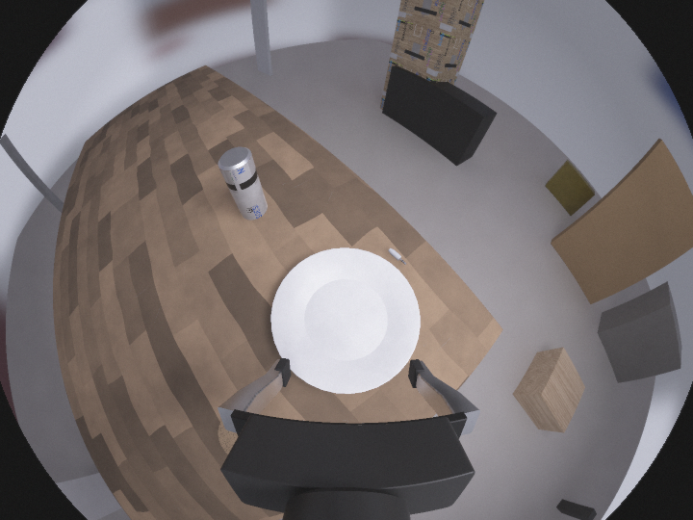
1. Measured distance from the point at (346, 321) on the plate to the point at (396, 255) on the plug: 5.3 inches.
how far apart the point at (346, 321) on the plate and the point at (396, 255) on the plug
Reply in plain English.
The Euclidean distance from the point at (346, 321) on the plate to the point at (396, 255) on the plug measures 5.3 inches.
